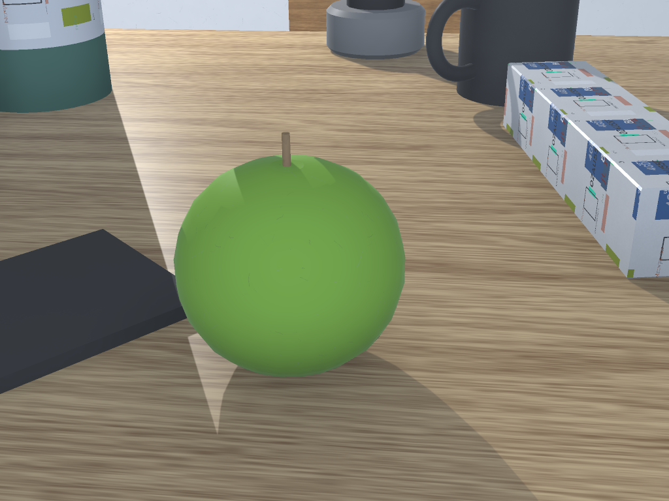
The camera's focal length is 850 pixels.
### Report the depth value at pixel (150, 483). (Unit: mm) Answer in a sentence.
The camera is separated from pixel (150, 483) by 231 mm.

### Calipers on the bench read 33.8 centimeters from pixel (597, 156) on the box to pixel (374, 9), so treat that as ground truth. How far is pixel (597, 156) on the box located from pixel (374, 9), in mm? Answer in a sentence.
A straight line from pixel (597, 156) on the box to pixel (374, 9) would be 338 mm long.

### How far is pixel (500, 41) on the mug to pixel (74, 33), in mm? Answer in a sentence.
The distance from pixel (500, 41) on the mug to pixel (74, 33) is 266 mm.

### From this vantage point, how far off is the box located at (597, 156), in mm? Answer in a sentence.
The depth of the box located at (597, 156) is 357 mm.

